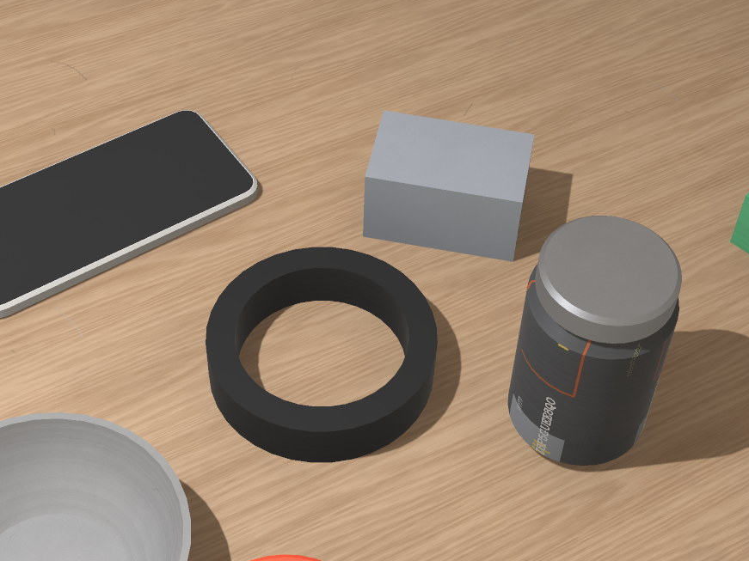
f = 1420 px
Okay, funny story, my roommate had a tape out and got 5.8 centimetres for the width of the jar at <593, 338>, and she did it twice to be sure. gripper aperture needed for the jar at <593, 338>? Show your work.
True size = 5.8 cm (your figure)
Answer: 5.8 cm
